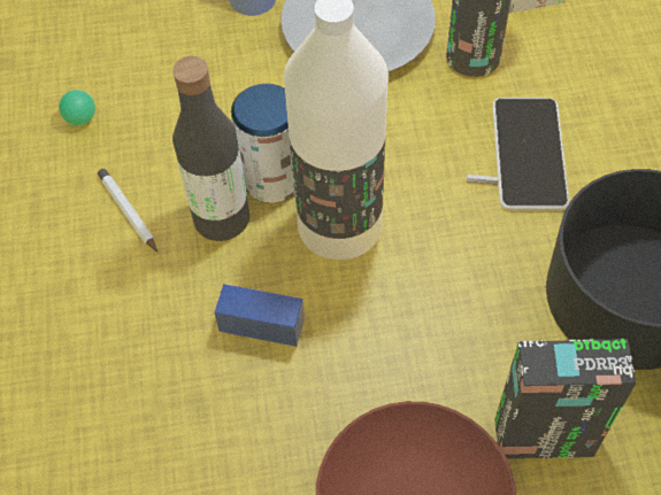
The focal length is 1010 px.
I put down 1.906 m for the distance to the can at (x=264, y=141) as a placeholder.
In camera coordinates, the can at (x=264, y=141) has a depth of 0.978 m.
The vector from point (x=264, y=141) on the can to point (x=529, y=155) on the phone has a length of 0.297 m.
